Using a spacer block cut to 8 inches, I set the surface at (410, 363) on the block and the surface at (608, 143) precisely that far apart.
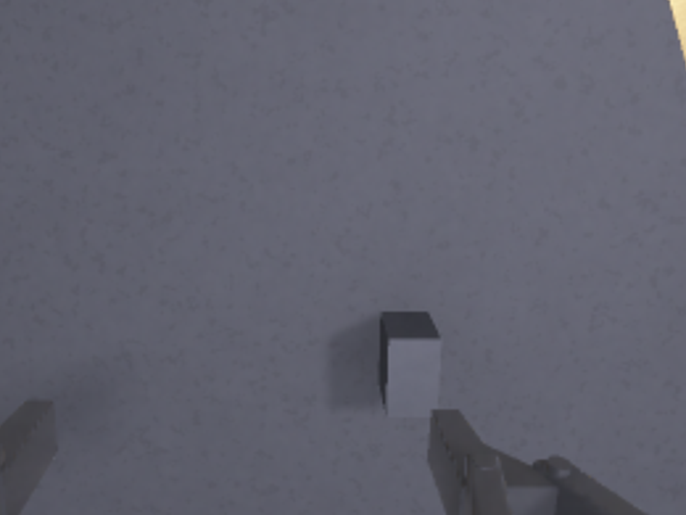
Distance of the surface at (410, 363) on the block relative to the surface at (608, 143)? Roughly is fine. Straight line: 8 inches.
